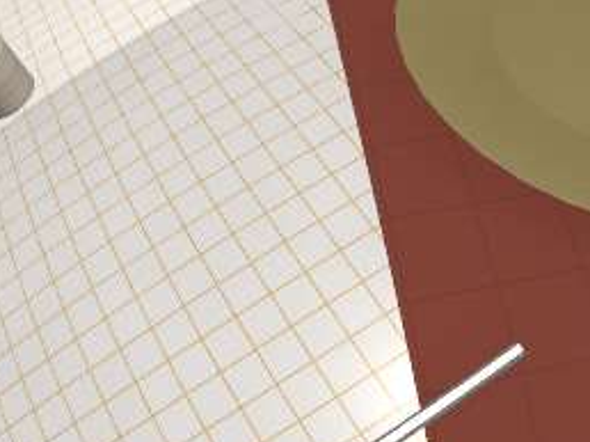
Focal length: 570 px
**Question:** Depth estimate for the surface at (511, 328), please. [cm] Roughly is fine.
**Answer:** Roughly 16 cm from the viewpoint.

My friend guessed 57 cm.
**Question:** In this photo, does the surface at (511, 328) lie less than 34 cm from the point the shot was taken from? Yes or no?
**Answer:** Yes.

